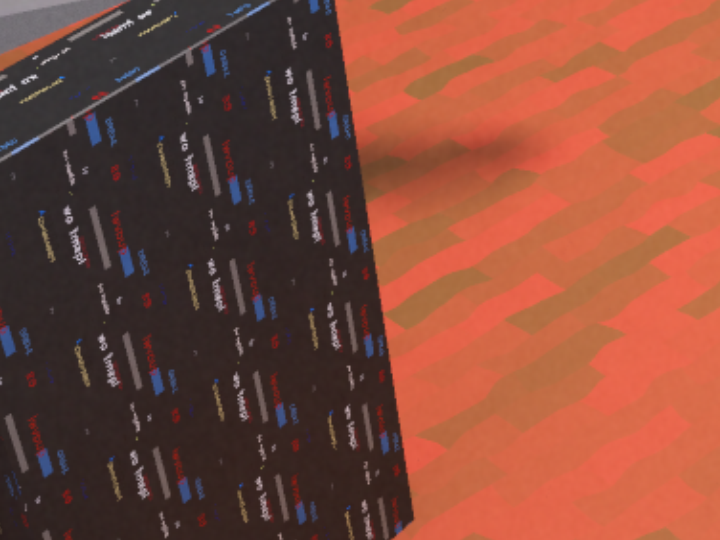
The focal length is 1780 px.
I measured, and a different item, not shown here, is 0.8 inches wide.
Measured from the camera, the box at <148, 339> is 29 inches away.
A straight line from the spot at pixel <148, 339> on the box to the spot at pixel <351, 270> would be 5 inches long.
